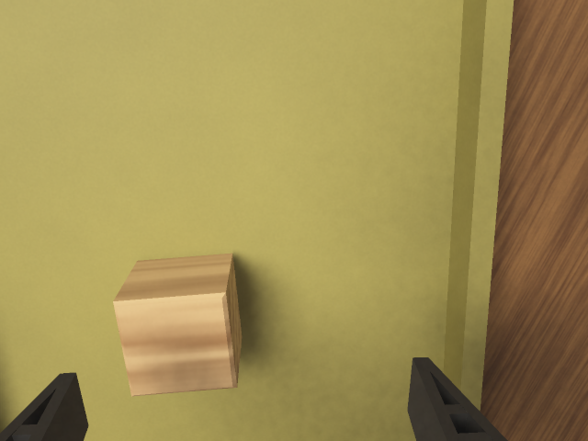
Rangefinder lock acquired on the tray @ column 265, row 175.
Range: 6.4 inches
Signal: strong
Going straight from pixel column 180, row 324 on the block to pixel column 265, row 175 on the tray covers 2 inches.
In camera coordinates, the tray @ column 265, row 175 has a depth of 6.4 inches.
